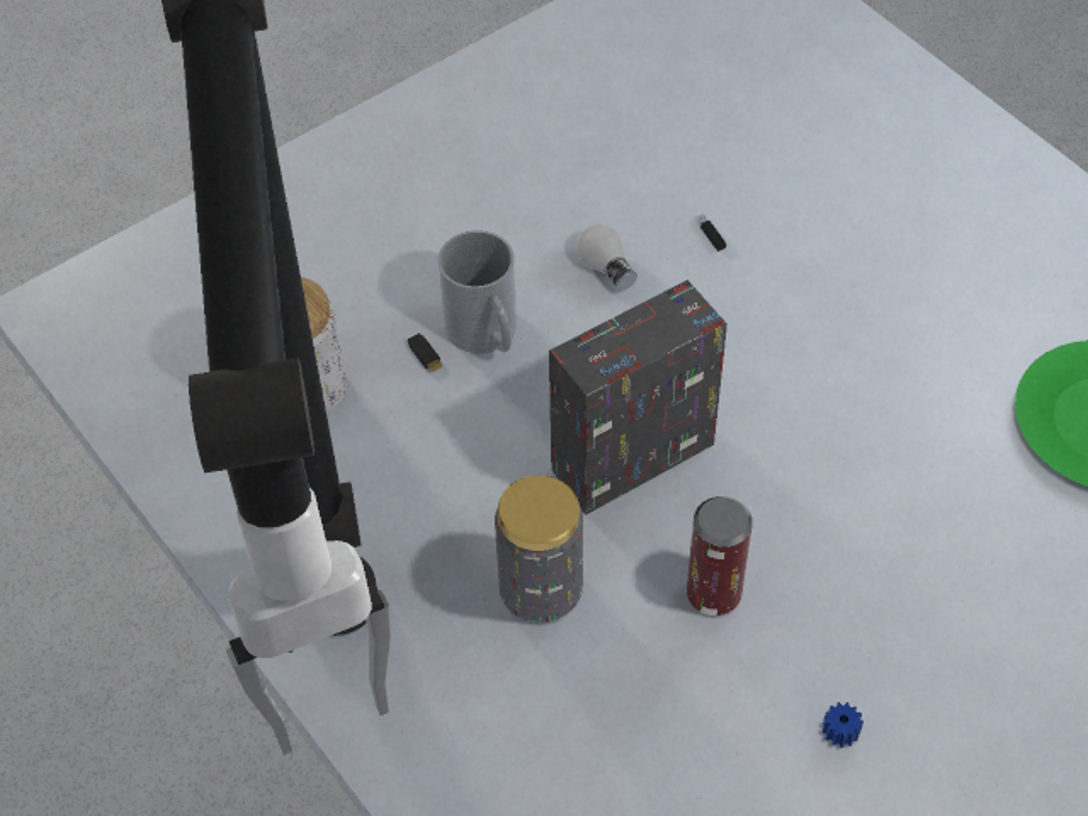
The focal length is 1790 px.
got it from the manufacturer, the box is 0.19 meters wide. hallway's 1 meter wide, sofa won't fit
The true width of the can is 0.05 meters.
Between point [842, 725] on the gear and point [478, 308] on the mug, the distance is 0.55 meters.
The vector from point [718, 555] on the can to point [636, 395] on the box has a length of 0.17 meters.
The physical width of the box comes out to 0.19 meters.
